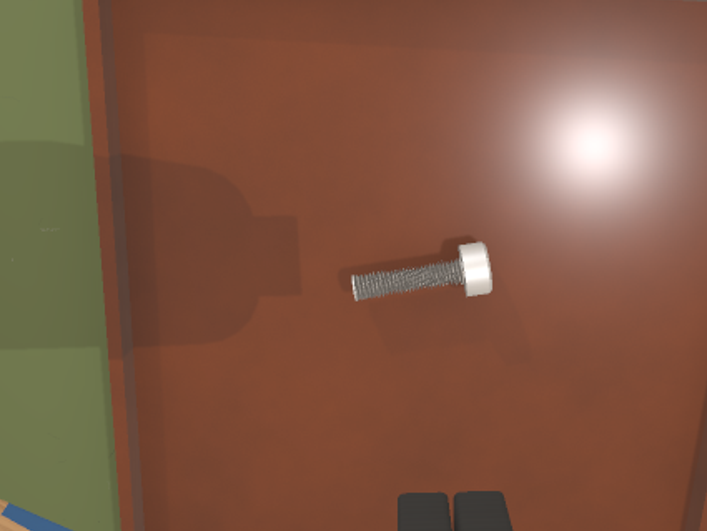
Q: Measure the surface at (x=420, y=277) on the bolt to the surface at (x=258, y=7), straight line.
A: Around 12.9 centimetres.
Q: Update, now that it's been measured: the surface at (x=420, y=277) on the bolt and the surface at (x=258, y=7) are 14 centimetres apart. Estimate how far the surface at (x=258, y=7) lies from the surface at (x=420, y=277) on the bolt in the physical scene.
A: 14 centimetres.
